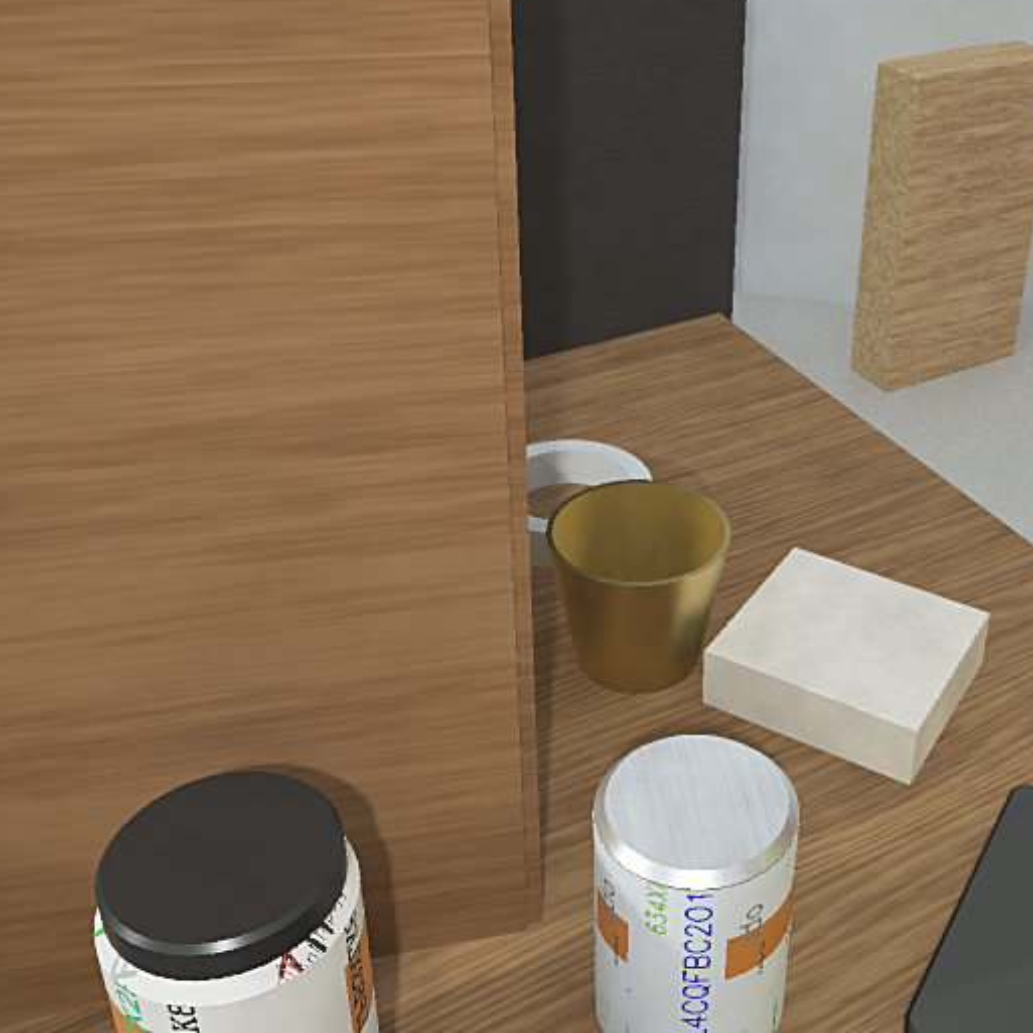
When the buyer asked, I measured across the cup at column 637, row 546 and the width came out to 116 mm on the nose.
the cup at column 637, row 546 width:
116 mm
